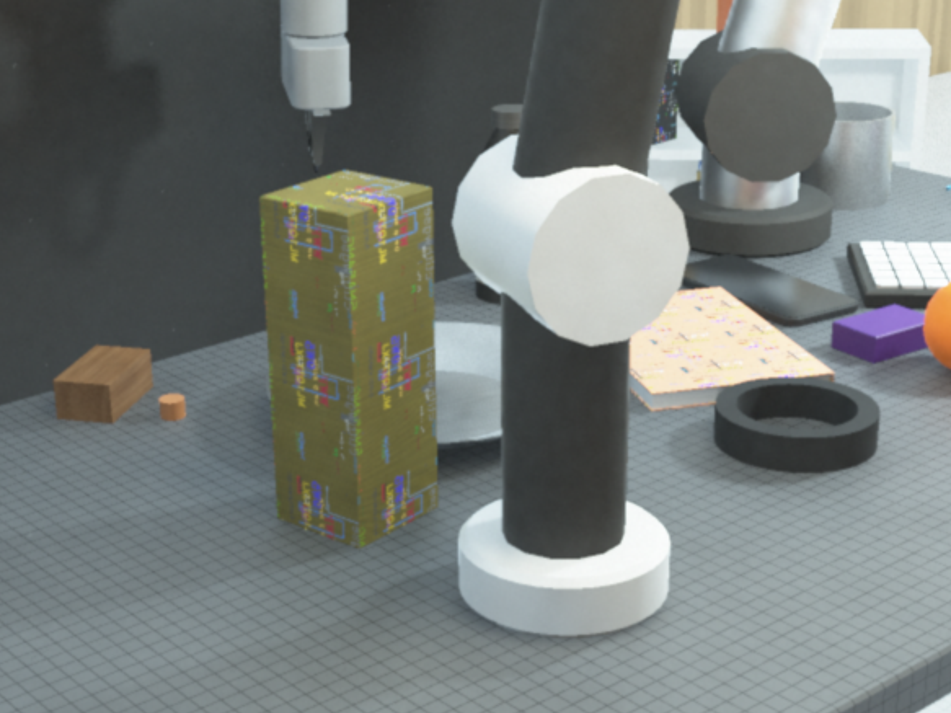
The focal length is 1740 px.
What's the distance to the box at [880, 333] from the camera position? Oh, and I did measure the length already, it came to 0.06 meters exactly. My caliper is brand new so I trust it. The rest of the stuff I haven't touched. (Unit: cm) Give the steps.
Physical size = 6.0 cm (your figure)
Opposite edges: (833, 348), (922, 323)
Size in the image = sqrt((922 - 833)^2 + (348 - 323)^2) = 92 px
Distance from the camera = focal length * physical size / size in the image = 1740 * 6.0 / 92 = 113.5 cm
